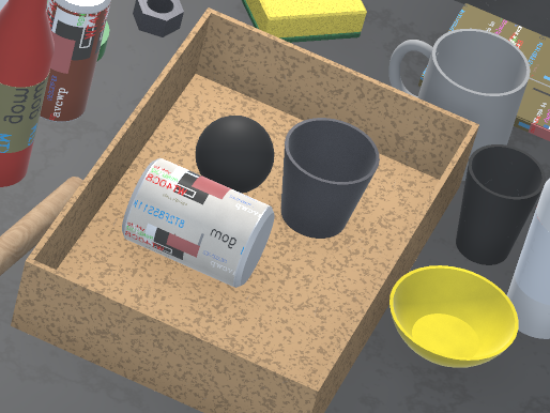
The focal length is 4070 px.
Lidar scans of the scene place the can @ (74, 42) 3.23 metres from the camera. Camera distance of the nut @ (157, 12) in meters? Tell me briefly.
The nut @ (157, 12) is at a depth of 3.42 metres.
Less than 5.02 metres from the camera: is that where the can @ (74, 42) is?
yes
